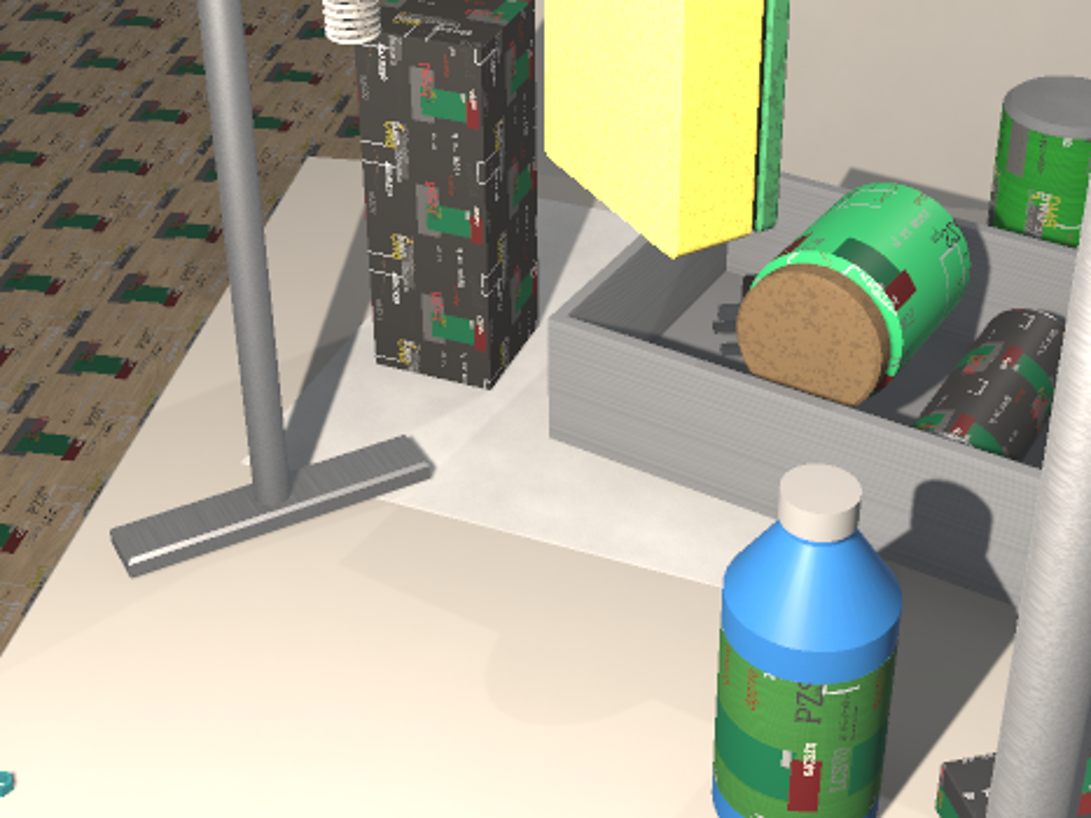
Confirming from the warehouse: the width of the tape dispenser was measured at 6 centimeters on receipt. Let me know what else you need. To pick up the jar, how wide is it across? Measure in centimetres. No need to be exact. 8 centimeters.
